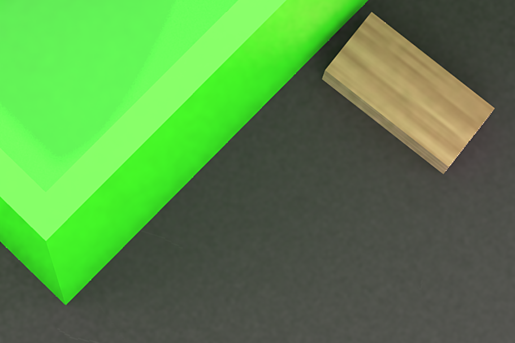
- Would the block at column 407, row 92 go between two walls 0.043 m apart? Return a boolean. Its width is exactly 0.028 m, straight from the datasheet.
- true
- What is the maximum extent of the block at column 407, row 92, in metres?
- ~0.053 m
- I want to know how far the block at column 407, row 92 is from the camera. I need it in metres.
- ~1.046 m
